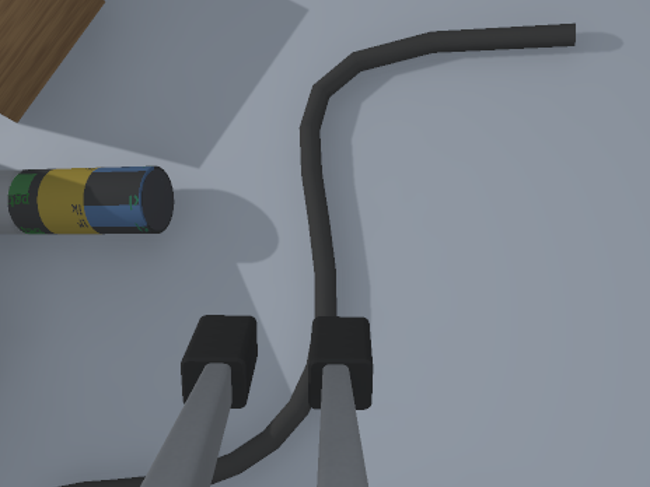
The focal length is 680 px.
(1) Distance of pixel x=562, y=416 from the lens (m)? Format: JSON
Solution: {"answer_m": 0.177}
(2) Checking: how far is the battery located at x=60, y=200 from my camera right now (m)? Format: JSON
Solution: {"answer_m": 0.209}
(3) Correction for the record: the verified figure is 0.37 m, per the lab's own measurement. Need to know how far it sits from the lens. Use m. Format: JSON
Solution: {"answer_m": 0.37}
